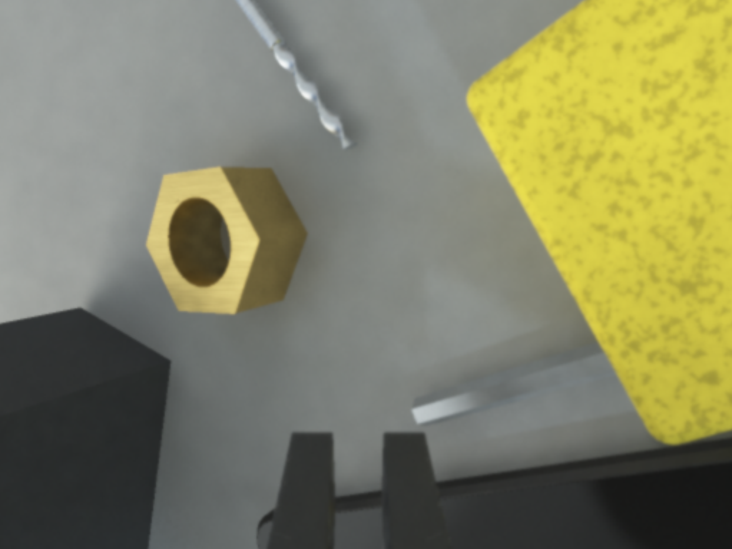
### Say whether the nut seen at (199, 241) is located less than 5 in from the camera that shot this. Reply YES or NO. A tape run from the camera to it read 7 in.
NO

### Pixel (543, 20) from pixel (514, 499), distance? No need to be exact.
roughly 4 in

